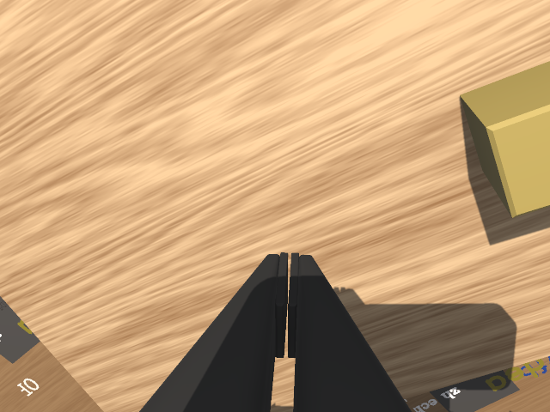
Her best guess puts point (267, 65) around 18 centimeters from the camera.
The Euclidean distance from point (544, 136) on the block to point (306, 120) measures 8.1 centimeters.
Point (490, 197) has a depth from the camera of 18.4 centimeters.
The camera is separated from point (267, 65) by 17.6 centimeters.
